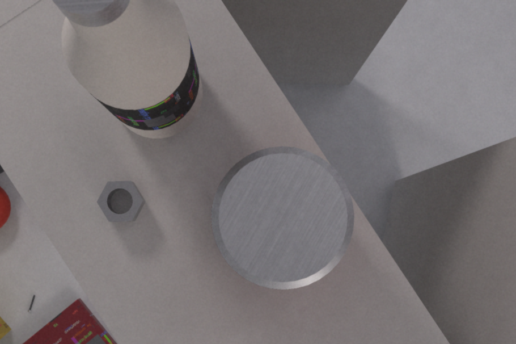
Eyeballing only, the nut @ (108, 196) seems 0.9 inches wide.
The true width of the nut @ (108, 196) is 1.2 inches.
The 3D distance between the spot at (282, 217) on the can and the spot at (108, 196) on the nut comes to 5.7 inches.
